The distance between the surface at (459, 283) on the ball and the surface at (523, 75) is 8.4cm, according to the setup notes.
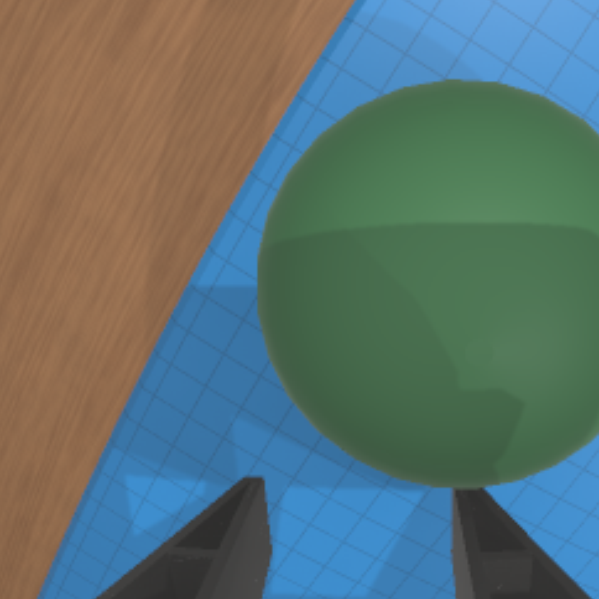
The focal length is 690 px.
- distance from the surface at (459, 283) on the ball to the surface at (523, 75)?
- From what you told me, 8.4cm.
